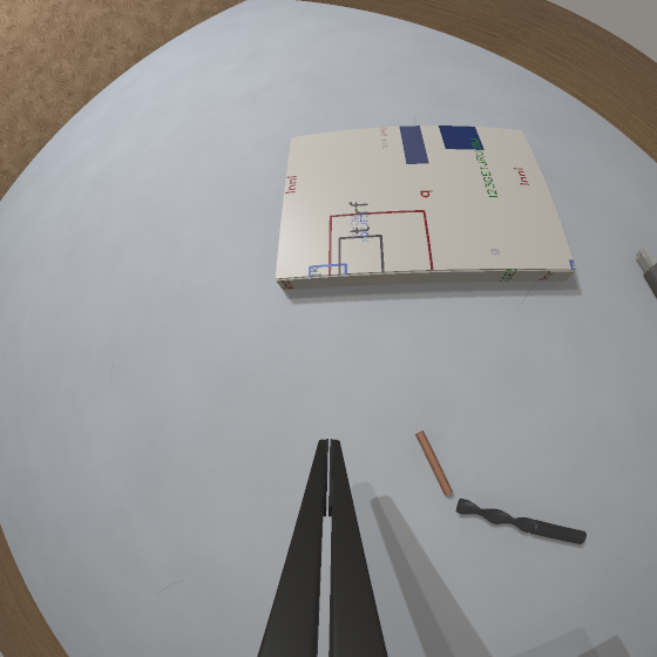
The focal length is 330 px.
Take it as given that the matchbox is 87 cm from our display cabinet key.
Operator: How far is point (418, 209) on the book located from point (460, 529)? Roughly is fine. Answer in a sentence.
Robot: The Euclidean distance from point (418, 209) on the book to point (460, 529) measures 18 cm.
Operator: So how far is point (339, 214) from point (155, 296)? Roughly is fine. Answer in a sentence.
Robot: In the real scene, point (339, 214) and point (155, 296) are separated by 15 cm, point to point.
